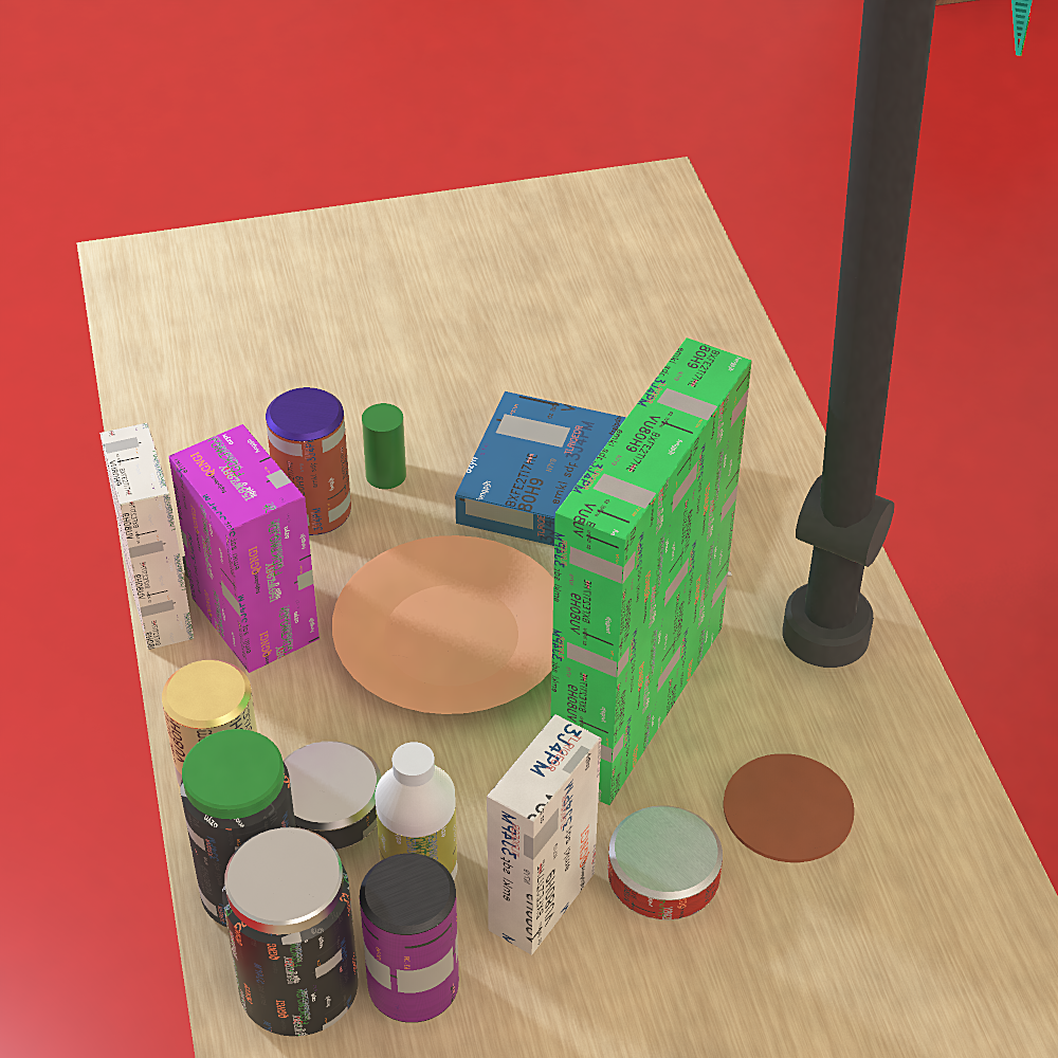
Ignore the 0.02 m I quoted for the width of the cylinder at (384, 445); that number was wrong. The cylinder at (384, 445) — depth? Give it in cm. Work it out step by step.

Physical size ≈ 3.5 cm
Opposite edges: (364, 447), (404, 445)
Apparent size = √((404 − 364)² + (447 − 445)²) = 40 px
Focal length ≈ 2050 px
Distance = focal length × physical size ÷ apparent size = 2050 × 3.5 ÷ 40 = 179.4 cm
